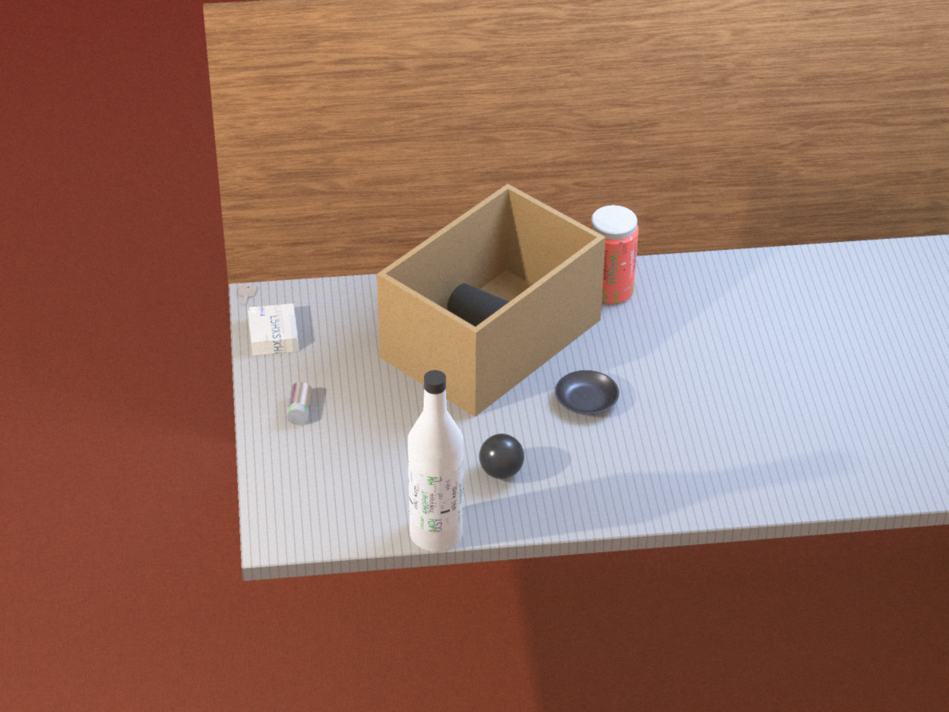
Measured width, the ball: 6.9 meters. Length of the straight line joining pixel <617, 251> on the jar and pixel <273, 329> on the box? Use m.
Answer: 0.55 meters.
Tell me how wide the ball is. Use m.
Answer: That 6.9 meters doesn't fit this picture. I'd estimate 0.06 meters.
